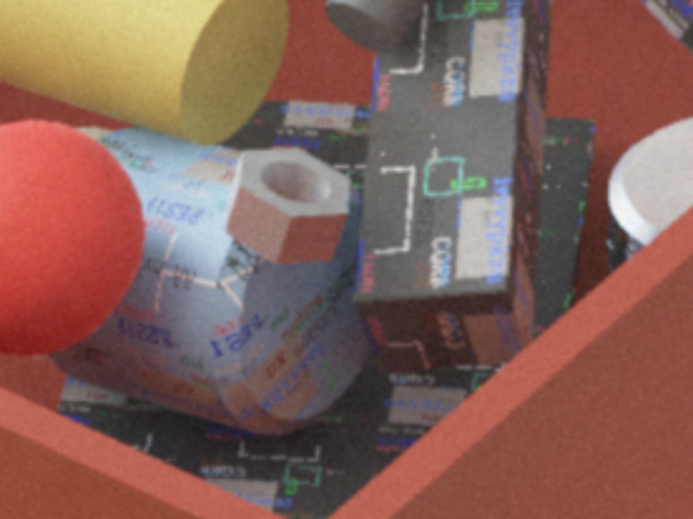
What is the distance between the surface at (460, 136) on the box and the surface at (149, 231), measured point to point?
0.1 m.
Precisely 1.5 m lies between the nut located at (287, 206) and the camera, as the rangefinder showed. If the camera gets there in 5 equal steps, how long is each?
0.3 m.
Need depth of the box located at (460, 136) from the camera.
1.6 m.
